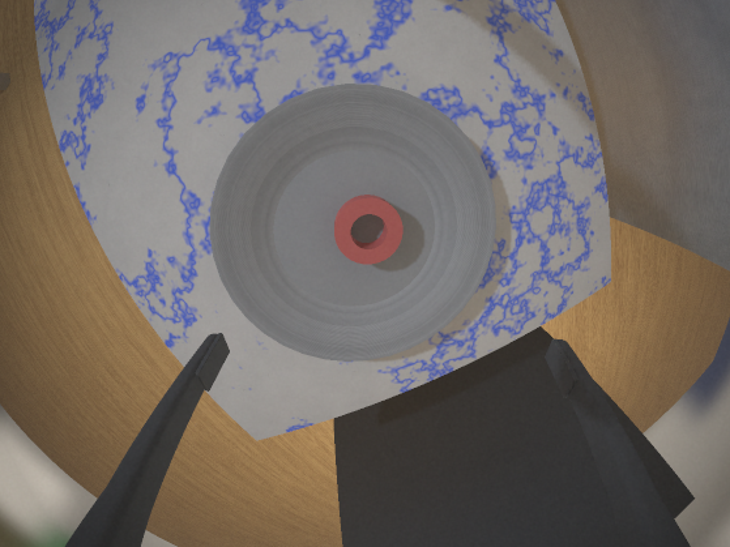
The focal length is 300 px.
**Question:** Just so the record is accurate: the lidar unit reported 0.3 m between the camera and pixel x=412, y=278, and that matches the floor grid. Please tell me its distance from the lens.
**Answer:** In camera coordinates, pixel x=412, y=278 has a depth of 0.3 m.

